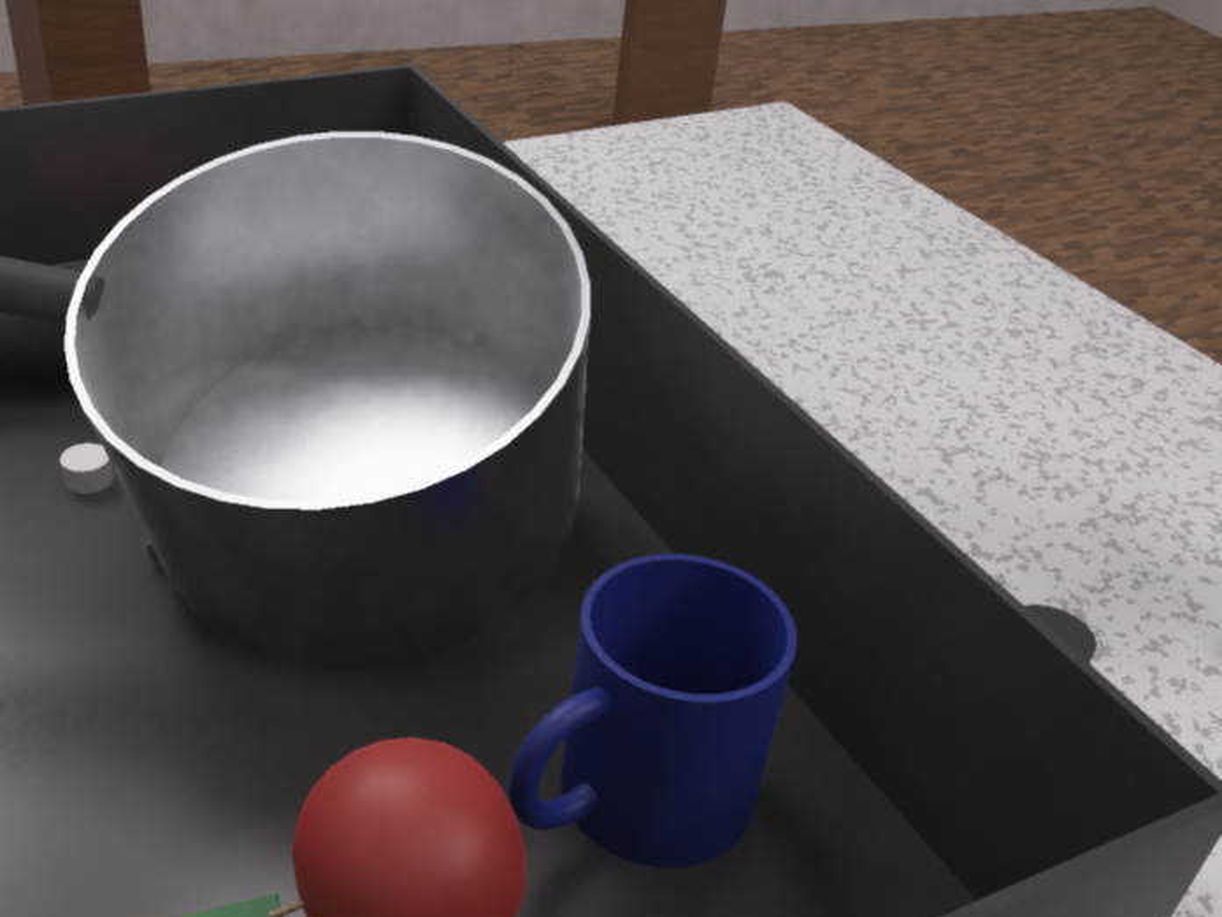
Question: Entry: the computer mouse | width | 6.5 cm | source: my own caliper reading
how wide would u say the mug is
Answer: 7.1 cm

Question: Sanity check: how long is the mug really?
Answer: 11.2 cm

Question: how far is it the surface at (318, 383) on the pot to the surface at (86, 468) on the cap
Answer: 11.6 cm

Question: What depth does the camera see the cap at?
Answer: 62.4 cm

